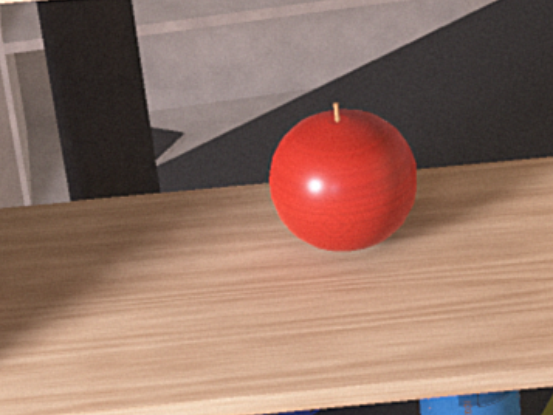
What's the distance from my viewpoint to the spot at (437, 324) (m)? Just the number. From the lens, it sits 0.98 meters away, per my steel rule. 0.98
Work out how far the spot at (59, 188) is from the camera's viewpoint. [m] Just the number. 2.5
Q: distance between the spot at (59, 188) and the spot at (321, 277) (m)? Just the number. 1.5
